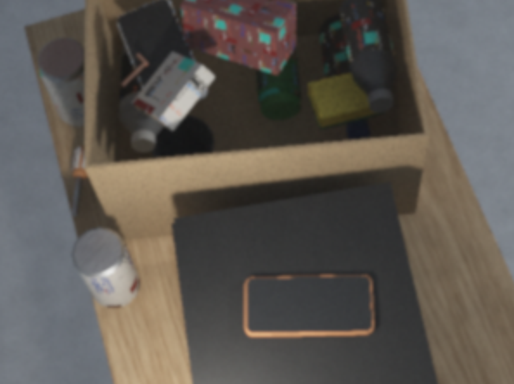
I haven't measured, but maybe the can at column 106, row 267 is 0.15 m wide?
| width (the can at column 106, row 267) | 0.06 m |
